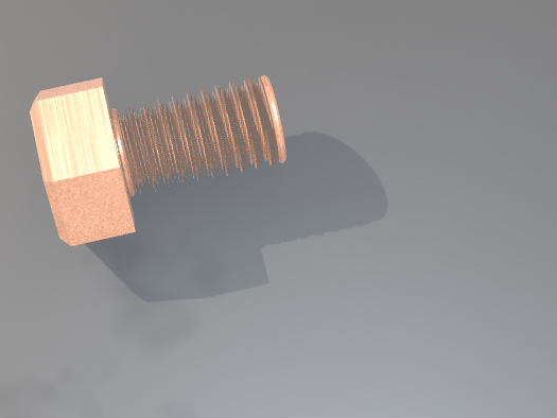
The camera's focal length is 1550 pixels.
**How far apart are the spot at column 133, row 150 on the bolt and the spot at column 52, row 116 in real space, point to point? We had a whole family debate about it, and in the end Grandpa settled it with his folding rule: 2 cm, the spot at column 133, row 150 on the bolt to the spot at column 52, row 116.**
2 cm.

